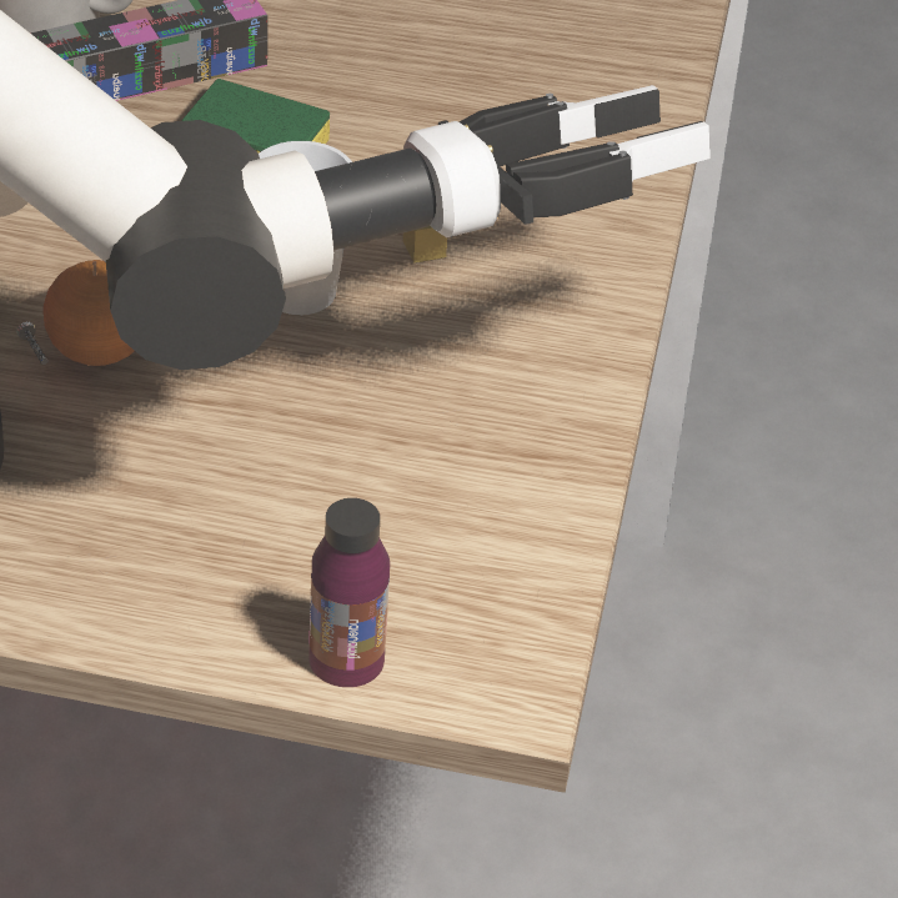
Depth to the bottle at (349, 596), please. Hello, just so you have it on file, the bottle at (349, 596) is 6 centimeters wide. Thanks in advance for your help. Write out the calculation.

Physical size ≈ 6.0 cm (given)
Edges: (311, 591), (388, 593)
Size in the image = √((388 − 311)² + (593 − 591)²) = 77 px
Focal length ≈ 2750 px
Depth = focal length × physical size / size in the image = 2750 × 6.0 / 77 = 214.3 cm
